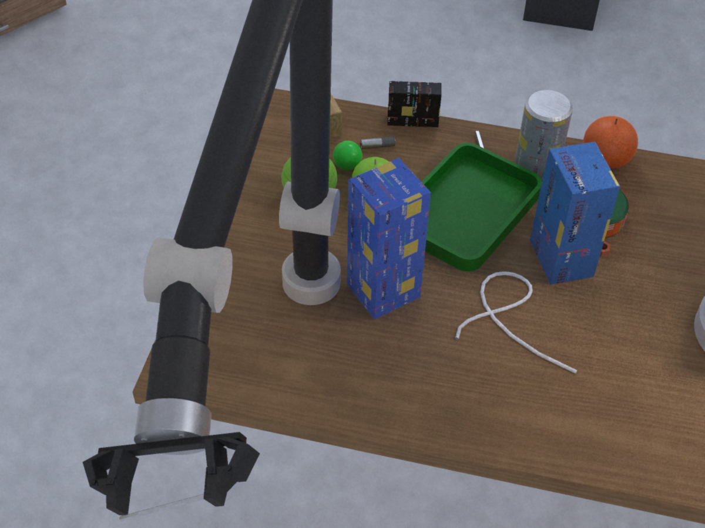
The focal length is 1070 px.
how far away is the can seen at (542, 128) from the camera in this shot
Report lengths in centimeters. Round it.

148 cm

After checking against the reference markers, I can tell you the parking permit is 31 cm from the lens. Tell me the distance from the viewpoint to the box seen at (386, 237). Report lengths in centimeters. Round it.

128 cm

